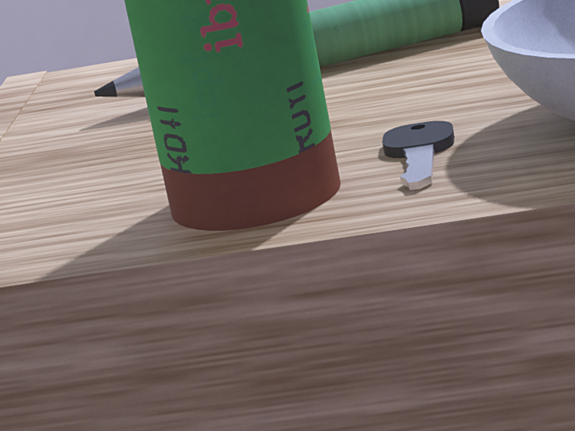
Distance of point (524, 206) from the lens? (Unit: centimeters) 45.2 centimeters
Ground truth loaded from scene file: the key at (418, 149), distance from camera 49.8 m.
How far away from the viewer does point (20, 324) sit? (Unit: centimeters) 47 centimeters
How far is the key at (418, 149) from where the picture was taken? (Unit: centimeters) I think there's been a mix-up: it looks like 49.8 centimeters, not 49.8 m.
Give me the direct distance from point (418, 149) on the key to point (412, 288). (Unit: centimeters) 5.2 centimeters
